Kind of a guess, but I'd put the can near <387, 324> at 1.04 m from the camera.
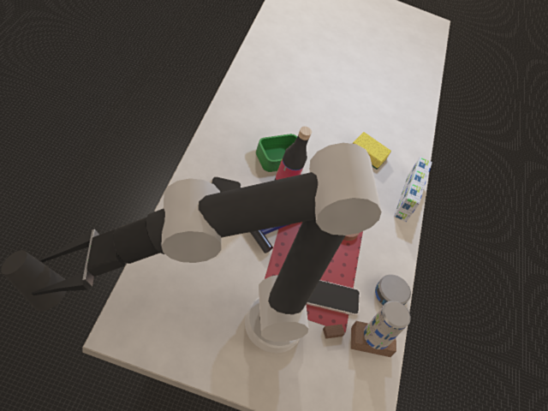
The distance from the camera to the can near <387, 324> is 1.28 m.
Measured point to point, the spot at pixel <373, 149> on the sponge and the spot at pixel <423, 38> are 0.71 m apart.
